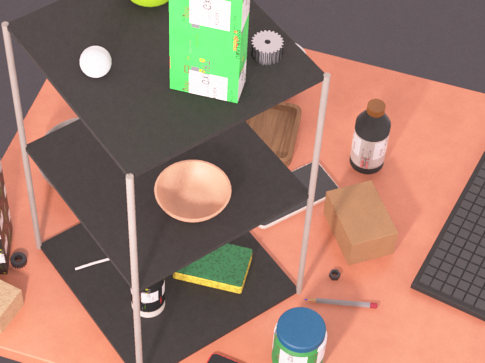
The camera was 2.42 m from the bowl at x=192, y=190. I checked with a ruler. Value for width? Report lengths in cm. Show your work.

Depth = 242.0 cm (from the question)
Opposite edges: (154, 191), (231, 191)
Span in the image = 231 − 154 = 77 px
Focal length ≈ 1290 px
True span = depth × span in the image ÷ focal length = 242.0 × 77 ÷ 1290 = 14.4 cm
